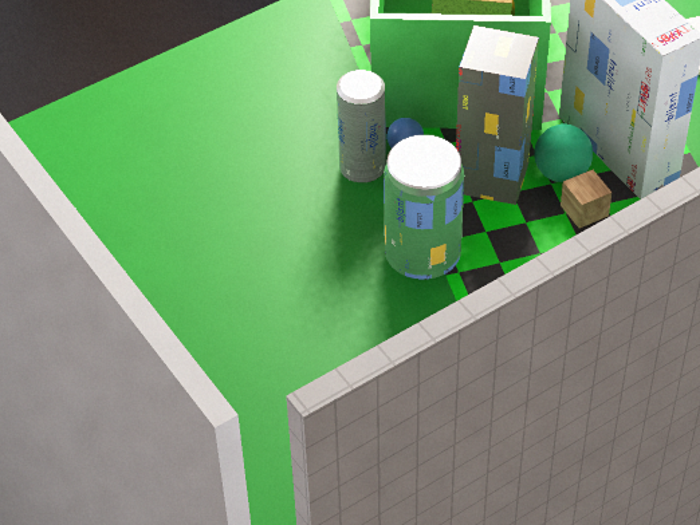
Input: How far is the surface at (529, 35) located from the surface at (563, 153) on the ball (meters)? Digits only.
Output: 0.14
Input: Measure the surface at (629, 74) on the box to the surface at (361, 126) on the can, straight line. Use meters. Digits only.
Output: 0.3
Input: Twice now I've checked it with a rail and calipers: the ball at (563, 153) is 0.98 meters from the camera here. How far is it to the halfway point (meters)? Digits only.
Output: 0.49
